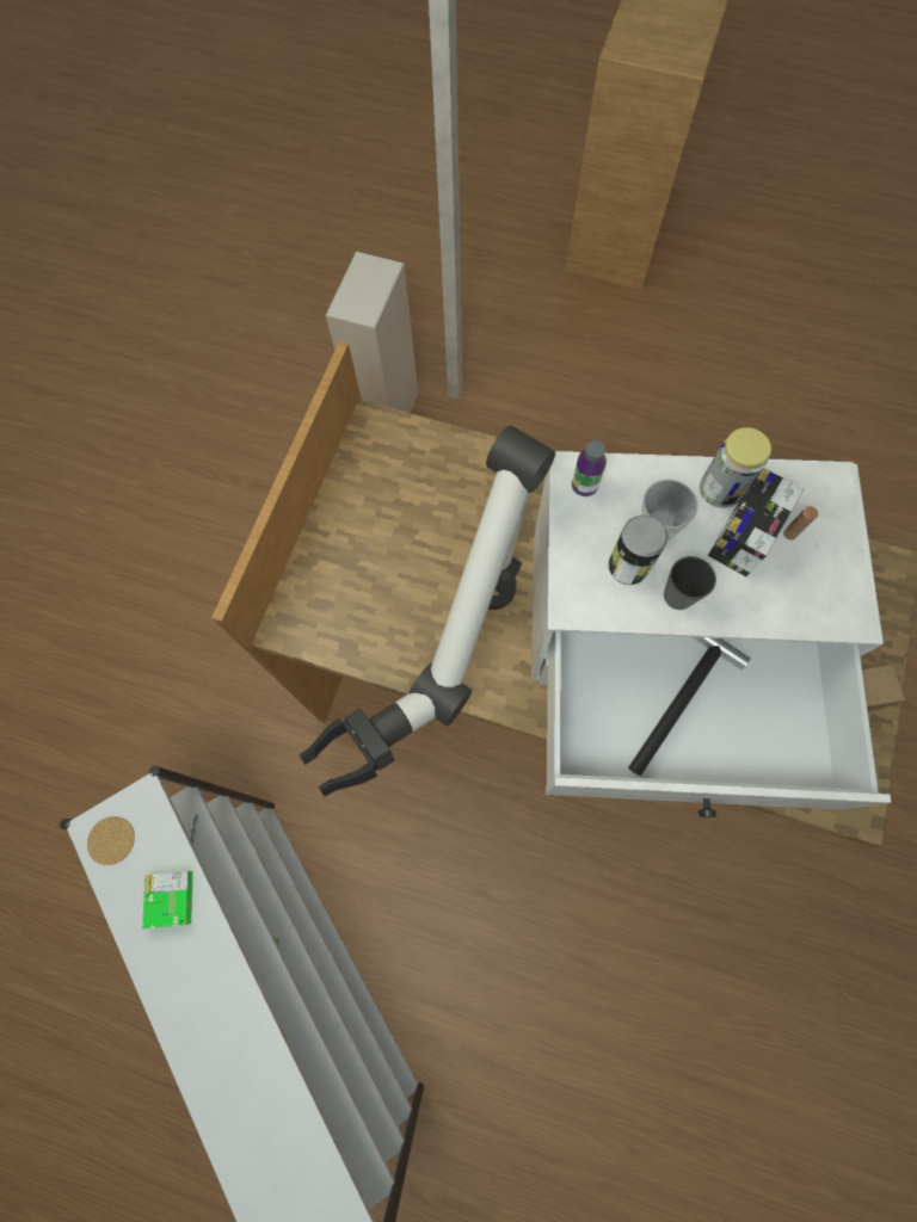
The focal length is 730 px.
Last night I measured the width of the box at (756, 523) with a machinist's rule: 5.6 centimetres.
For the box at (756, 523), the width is 5.6 centimetres.
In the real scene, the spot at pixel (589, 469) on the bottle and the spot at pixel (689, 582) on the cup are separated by 18.6 centimetres, point to point.
